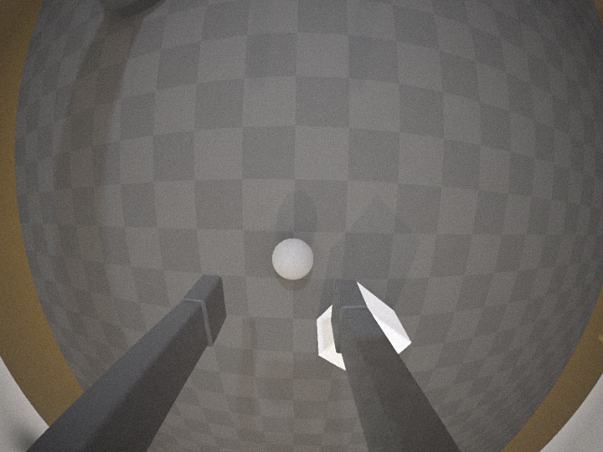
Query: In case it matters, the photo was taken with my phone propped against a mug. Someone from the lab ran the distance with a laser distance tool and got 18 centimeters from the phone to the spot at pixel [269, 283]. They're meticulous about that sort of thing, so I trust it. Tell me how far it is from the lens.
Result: 18 centimeters
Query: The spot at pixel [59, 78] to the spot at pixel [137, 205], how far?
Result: Approx. 18 centimeters
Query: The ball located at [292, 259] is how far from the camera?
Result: Approx. 14.8 centimeters
